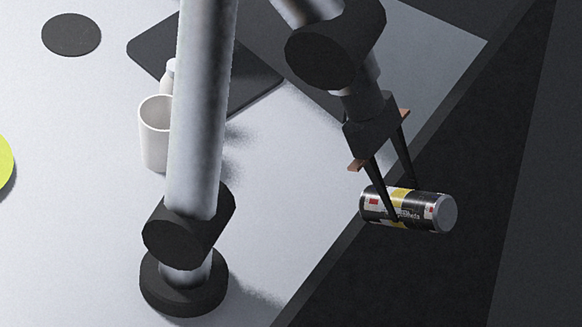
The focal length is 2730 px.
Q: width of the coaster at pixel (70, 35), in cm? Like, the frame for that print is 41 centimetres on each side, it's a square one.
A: 9
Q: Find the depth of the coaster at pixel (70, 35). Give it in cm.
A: 438
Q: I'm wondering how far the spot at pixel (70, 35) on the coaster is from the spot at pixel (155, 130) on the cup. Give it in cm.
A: 34
